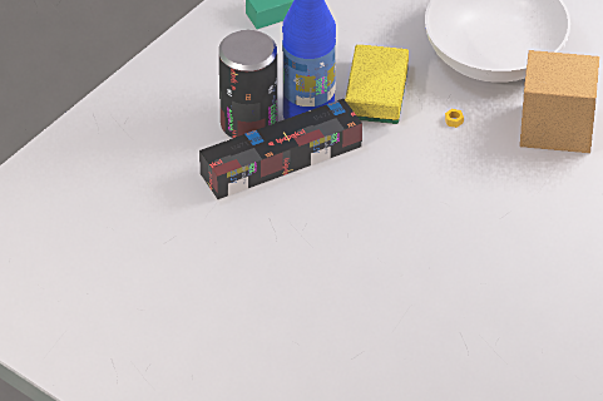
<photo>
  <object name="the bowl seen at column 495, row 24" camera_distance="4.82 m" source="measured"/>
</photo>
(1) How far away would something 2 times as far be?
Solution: 9.64 m
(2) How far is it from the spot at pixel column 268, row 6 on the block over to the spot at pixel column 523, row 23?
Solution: roughly 0.42 m
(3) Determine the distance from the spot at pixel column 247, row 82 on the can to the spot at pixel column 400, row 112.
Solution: roughly 0.29 m
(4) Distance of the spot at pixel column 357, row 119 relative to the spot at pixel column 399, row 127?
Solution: roughly 0.1 m
